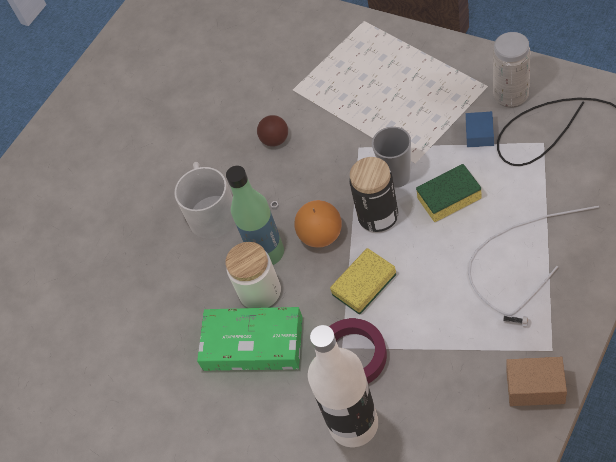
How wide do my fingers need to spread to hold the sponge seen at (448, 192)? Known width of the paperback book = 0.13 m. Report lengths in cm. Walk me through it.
Depth ≈ 162.9 cm
Edges: (440, 175), (458, 210)
Apparent size = √((458 − 440)² + (210 − 175)²) = 39 px
Focal length ≈ 970 px
True size = depth × apparent size / focal length = 162.9 × 39 / 970 = 6.5 cm
